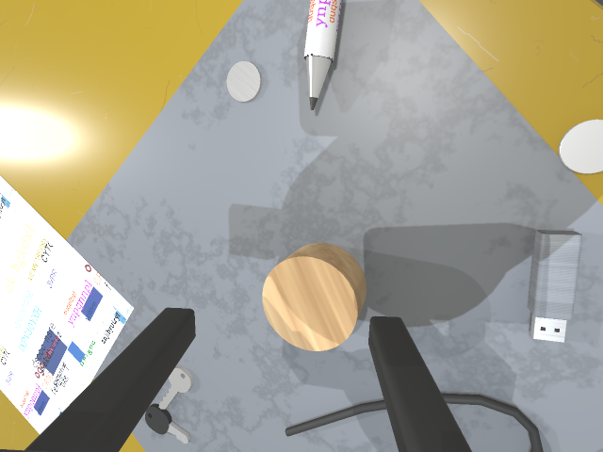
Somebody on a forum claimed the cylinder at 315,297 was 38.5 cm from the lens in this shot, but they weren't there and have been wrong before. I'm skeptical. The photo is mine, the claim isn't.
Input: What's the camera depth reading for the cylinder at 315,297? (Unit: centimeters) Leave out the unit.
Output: 15.9
